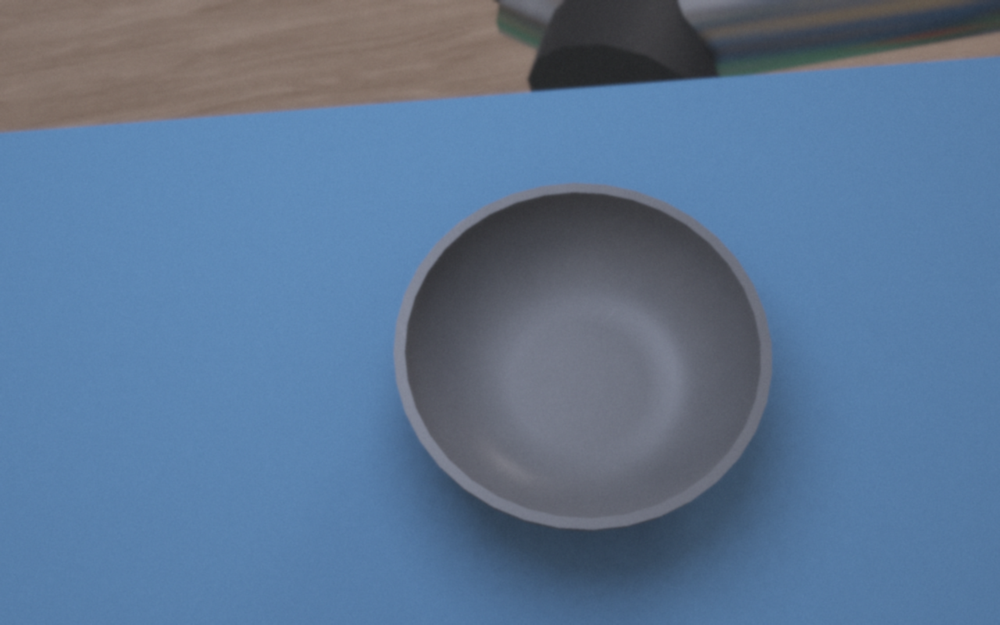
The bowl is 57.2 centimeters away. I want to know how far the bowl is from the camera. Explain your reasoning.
Depth ≈ 57.2 cm, as given
No estimate is needed, so the answer is 57.2 cm.
